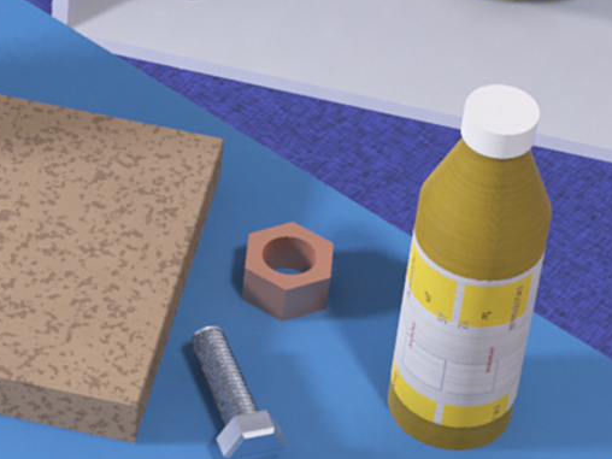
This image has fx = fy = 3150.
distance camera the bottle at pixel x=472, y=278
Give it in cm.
131
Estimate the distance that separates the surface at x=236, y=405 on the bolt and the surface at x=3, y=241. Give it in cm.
14
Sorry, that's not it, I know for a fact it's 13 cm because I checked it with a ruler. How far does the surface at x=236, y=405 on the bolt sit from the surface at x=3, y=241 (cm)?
13
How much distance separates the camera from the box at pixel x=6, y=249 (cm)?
134
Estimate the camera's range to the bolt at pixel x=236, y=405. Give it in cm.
130
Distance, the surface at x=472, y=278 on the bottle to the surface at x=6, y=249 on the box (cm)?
22
